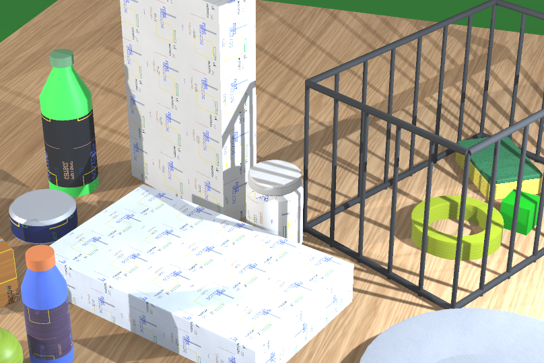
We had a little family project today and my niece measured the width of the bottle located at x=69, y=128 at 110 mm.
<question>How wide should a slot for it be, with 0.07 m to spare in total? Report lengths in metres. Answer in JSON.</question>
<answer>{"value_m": 0.18}</answer>
